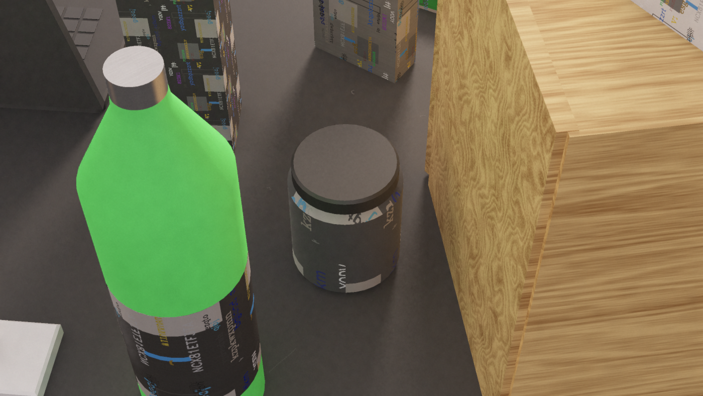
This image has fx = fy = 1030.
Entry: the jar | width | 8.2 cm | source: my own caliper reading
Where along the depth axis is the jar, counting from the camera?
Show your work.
True span ≈ 8.2 cm (from the question)
Edges: (289, 208), (401, 208)
Span in the image = 401 - 289 = 112 px
Distance from the camera = focal length * true span / span in the image = 1030 * 8.2 / 112 = 75.4 cm
